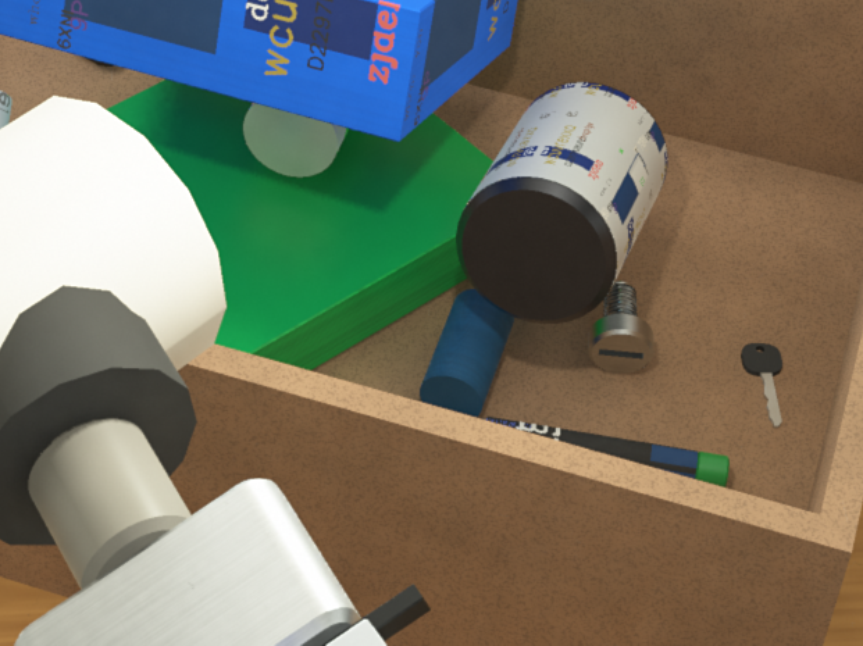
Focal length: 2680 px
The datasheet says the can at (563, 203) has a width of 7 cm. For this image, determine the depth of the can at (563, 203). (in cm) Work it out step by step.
Actual size ≈ 7.0 cm (your figure)
Opposite edges: (491, 166), (635, 238)
Apparent size = √((635 - 491)² + (238 - 166)²) = 161 px
Depth = focal length × actual size / apparent size = 2680 × 7.0 / 161 = 116.5 cm
